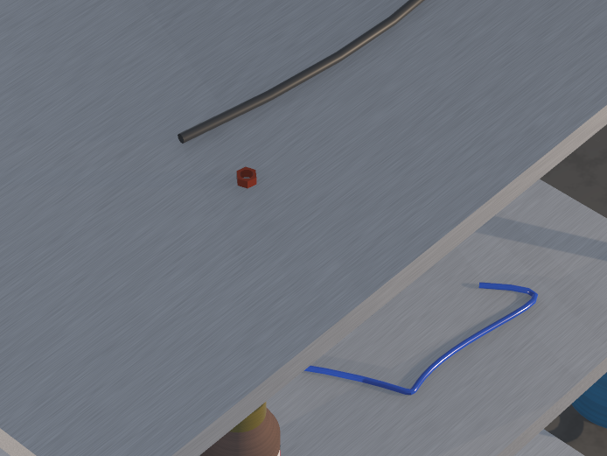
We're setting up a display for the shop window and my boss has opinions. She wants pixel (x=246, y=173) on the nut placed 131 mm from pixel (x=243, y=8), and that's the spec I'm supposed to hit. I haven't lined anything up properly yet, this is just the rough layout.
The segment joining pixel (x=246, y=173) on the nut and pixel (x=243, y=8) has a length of 134 mm.
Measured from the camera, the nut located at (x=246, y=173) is 1181 mm away.
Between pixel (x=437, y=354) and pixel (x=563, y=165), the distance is 502 mm.
